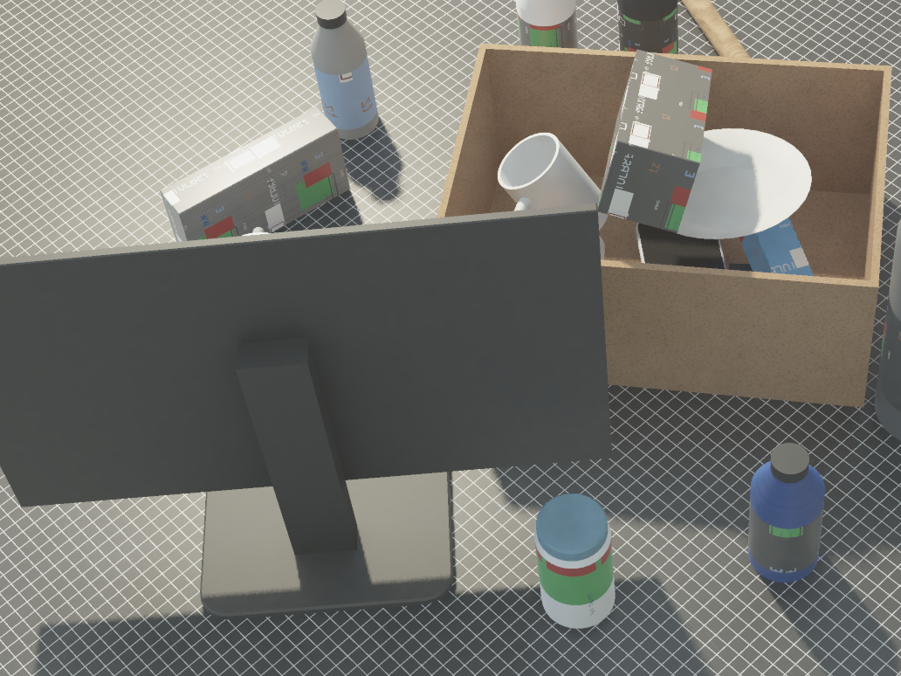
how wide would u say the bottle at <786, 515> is 0.06 m.
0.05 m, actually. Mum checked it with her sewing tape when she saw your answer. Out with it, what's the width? 0.05 m.
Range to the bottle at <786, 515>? 1.28 m.
